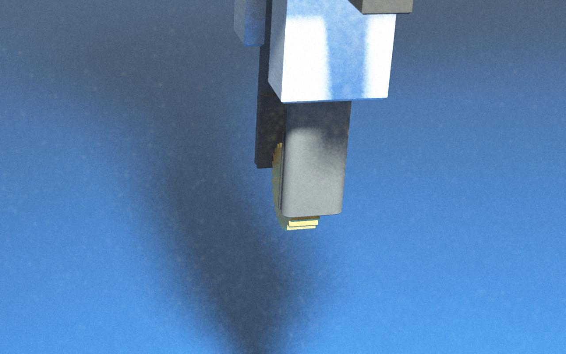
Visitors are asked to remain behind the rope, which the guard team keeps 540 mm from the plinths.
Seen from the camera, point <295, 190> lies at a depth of 324 mm.
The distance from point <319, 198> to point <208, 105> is 620 mm.
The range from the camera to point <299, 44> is 291 mm.
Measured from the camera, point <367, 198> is 686 mm away.
